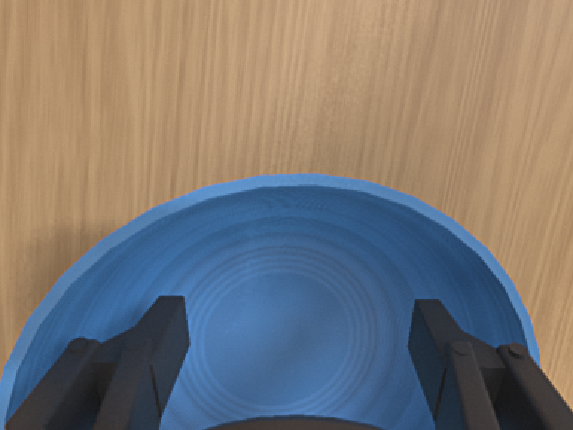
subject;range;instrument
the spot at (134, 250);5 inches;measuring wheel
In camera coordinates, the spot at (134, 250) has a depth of 5 inches.
